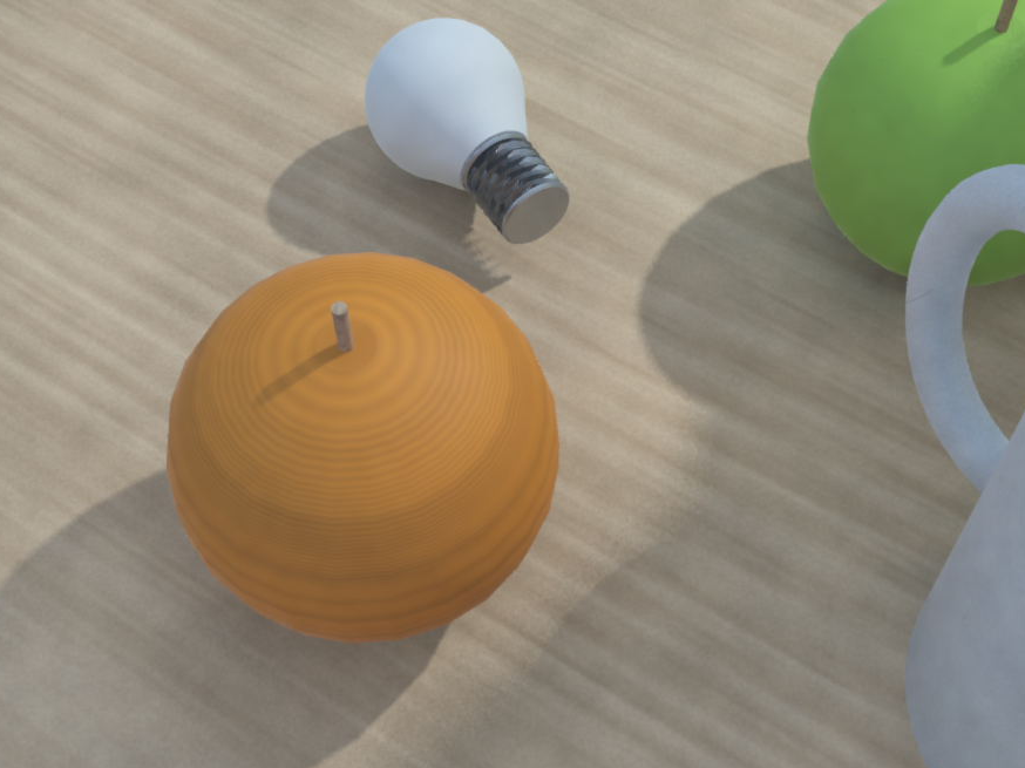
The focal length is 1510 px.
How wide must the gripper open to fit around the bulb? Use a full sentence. The width across the bulb works out to 3 cm.
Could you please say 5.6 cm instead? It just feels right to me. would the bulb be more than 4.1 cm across No
